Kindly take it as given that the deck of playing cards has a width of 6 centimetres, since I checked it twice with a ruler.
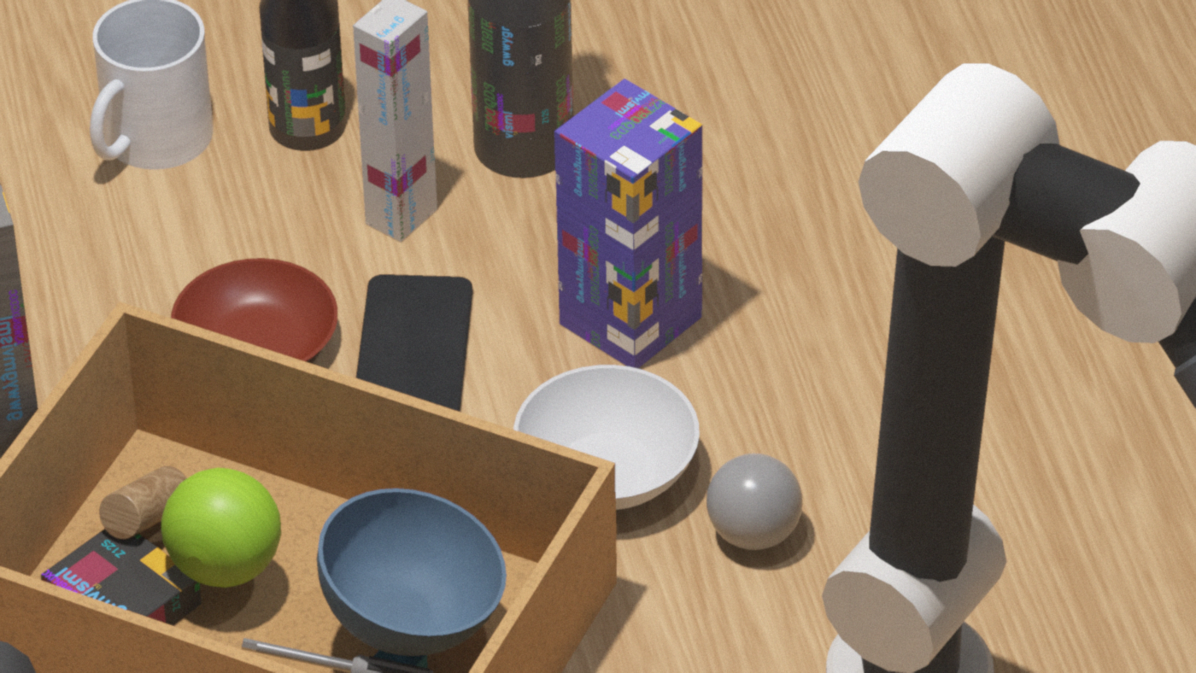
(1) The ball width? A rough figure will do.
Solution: 7 centimetres
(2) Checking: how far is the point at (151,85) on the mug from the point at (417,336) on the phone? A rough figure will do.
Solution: 28 centimetres
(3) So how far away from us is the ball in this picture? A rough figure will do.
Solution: 332 centimetres
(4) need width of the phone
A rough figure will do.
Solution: 8 centimetres
